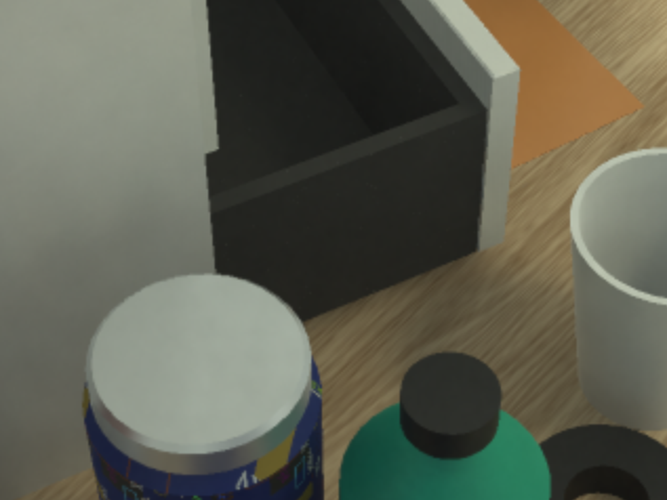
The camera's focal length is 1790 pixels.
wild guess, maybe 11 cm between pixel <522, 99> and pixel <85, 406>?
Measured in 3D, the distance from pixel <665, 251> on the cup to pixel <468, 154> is 9 cm.
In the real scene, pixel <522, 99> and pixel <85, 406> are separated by 34 cm, point to point.
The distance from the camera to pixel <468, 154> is 70 cm.
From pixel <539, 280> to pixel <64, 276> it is 23 cm.
